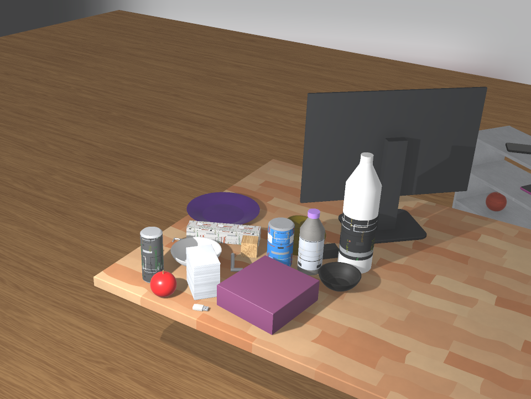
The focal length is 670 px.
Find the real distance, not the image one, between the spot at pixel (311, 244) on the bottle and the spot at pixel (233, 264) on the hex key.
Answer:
It's about 0.21 m.
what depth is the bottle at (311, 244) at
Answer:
Roughly 1.65 m.
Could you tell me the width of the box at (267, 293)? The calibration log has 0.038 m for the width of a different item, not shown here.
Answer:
0.18 m
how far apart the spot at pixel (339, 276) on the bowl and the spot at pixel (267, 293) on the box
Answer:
Approximately 0.25 m.
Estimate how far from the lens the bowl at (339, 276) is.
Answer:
Approximately 1.68 m.
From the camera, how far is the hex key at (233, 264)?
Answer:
About 1.71 m.
